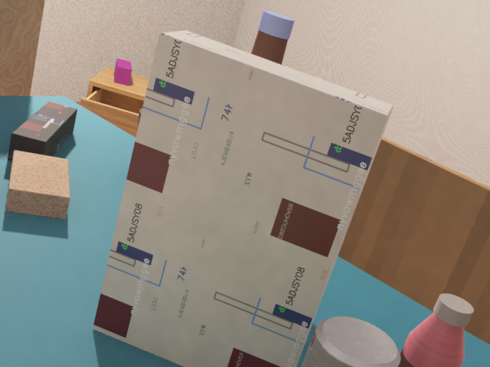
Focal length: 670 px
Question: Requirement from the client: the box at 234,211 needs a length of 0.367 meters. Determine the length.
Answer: 0.276 meters

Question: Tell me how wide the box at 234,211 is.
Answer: 0.184 meters

